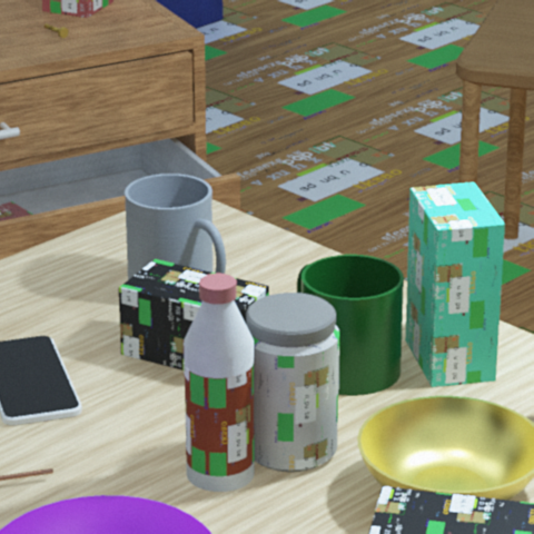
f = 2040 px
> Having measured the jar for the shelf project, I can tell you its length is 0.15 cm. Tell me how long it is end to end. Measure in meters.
That 0.15 cm doesn't fit this picture. I'd estimate 0.15 m.
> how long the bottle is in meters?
Approx. 0.19 m.
